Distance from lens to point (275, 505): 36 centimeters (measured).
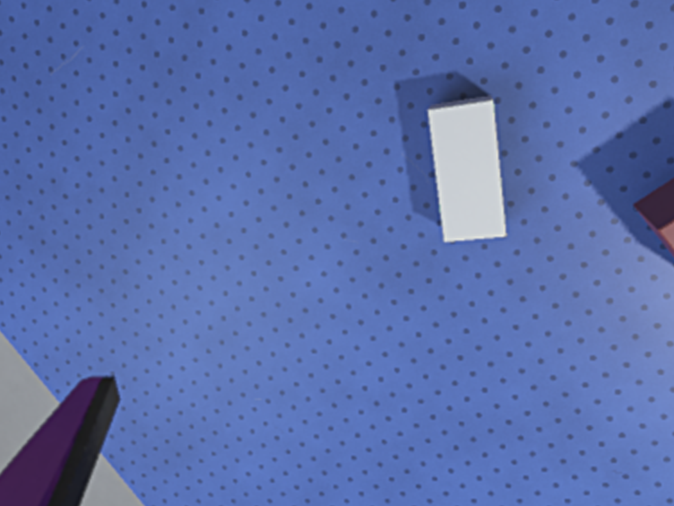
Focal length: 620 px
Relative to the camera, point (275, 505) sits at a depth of 36 centimeters.
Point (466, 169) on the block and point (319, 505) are 21 centimeters apart.
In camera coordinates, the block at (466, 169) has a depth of 26 centimeters.
